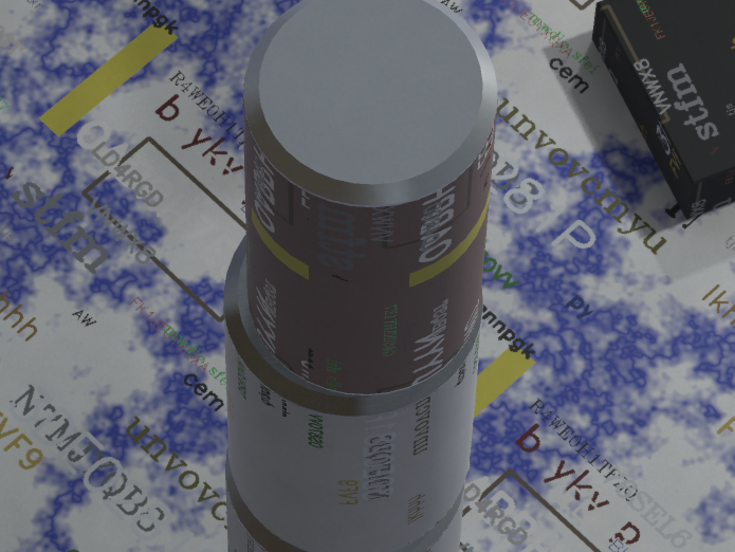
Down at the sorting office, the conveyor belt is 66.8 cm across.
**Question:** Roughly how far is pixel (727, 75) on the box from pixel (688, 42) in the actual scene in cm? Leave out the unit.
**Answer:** 1.9

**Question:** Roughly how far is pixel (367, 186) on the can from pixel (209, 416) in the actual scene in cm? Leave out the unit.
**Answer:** 43.4

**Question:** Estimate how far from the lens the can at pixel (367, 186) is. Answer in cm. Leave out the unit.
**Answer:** 110

